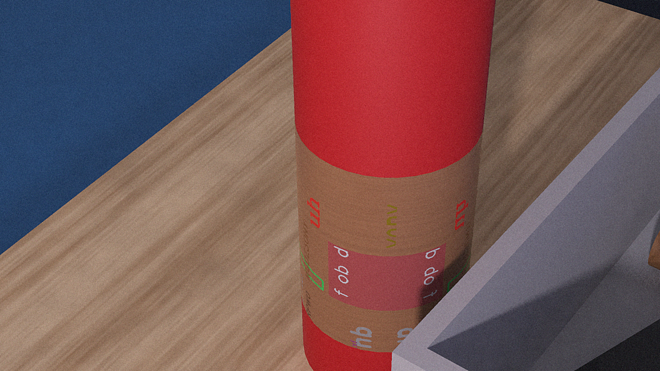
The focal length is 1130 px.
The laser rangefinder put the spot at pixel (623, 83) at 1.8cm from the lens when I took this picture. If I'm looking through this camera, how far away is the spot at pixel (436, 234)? 52.6cm
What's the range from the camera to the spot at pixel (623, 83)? That 1.8cm doesn't fit this picture. I'd estimate 81.4cm.
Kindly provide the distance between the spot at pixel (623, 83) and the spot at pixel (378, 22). 41.5cm
